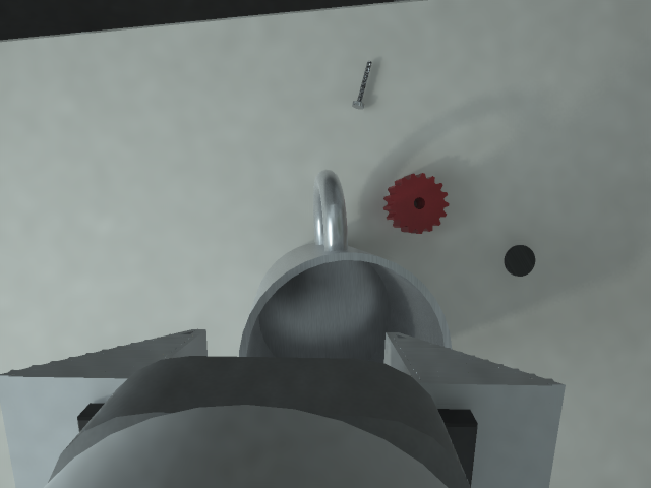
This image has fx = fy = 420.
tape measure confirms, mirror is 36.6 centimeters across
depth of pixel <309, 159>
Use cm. about 25 centimeters
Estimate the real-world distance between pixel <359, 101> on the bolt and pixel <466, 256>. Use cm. about 11.5 centimeters
